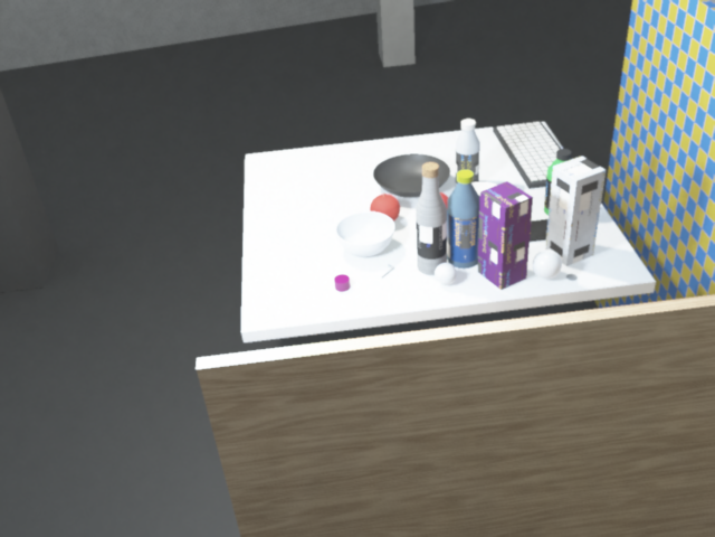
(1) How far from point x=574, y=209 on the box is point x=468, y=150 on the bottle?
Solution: 0.34 m.
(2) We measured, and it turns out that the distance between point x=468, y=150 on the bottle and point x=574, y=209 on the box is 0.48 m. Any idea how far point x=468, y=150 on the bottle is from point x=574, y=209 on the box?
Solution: 0.48 m.
